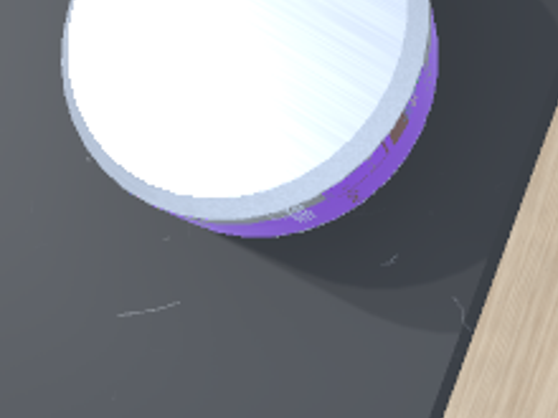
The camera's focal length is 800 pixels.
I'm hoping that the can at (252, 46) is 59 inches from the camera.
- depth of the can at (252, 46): 7 inches.
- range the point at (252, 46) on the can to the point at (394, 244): 2 inches.
